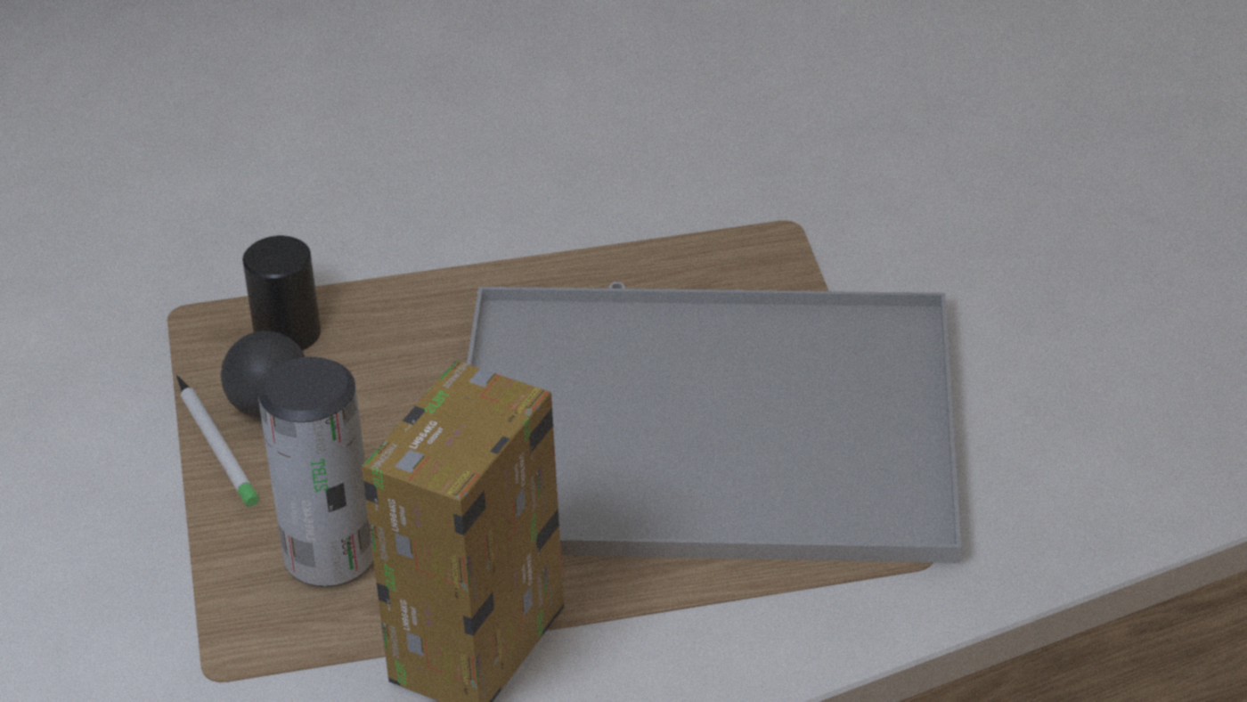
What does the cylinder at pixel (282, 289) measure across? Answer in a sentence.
The physical width of the cylinder at pixel (282, 289) comes out to 0.04 metres.
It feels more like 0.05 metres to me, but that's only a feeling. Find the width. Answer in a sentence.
The true width of the cylinder at pixel (282, 289) is 0.04 metres.
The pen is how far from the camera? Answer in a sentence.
In camera coordinates, the pen has a depth of 1.57 metres.
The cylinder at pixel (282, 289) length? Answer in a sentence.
Along its longest axis, the cylinder at pixel (282, 289) measures 0.06 metres.
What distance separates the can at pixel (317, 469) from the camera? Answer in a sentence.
The camera depth at the can at pixel (317, 469) is 1.43 metres.
